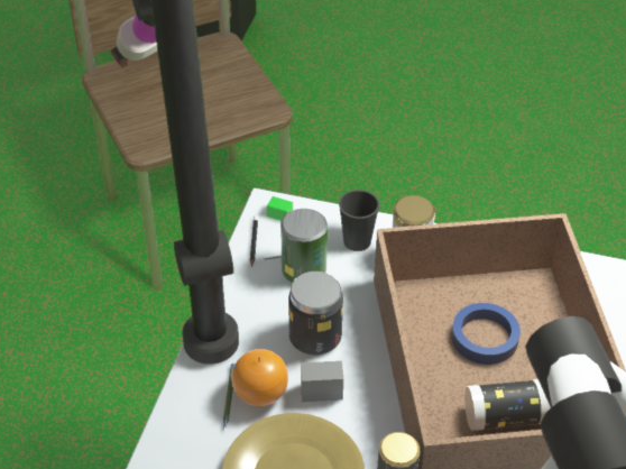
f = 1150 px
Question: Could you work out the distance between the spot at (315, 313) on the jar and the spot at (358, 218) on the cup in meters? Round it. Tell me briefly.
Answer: Just about 0.2 m.

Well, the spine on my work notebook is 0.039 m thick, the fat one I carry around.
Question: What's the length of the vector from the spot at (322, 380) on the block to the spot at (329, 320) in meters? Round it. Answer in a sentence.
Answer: I'd say 0.1 m.

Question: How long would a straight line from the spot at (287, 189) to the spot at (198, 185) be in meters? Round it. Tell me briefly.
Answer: Roughly 1.5 m.

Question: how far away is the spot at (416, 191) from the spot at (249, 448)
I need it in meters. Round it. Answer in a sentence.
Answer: I get 1.8 m.

